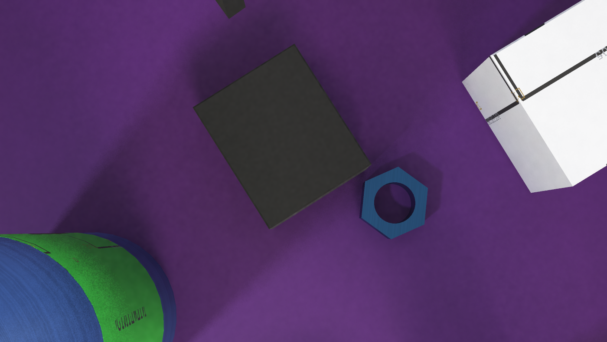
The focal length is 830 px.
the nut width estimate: 37 millimeters.
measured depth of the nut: 421 millimeters.
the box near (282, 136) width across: 58 millimeters.
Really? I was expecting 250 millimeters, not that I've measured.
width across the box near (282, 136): 58 millimeters.
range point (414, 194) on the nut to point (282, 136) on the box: 76 millimeters.
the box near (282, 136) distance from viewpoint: 398 millimeters.
